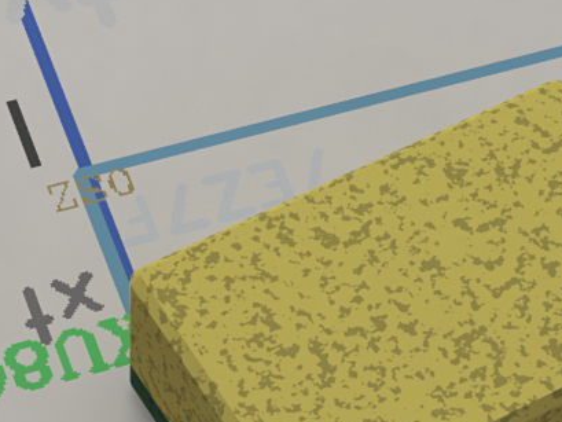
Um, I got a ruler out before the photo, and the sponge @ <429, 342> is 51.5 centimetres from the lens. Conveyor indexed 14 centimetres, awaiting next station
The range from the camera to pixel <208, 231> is 56.5 centimetres.
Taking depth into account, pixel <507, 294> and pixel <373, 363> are 2.5 centimetres apart.
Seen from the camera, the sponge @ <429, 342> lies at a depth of 51.5 centimetres.
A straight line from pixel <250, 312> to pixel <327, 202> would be 2.5 centimetres long.
